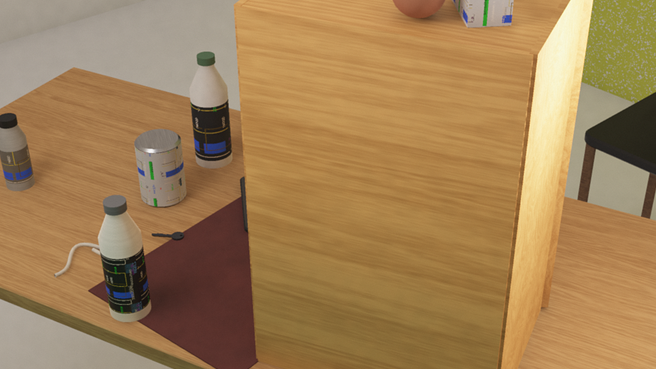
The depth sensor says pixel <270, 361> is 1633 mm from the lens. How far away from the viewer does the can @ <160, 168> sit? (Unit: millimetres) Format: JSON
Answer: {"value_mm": 1992}
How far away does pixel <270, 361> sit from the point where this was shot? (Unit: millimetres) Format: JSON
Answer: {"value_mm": 1633}
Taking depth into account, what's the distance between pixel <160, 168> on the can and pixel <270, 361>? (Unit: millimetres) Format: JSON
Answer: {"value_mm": 545}
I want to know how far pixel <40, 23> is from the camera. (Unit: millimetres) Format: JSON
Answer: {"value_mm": 5562}
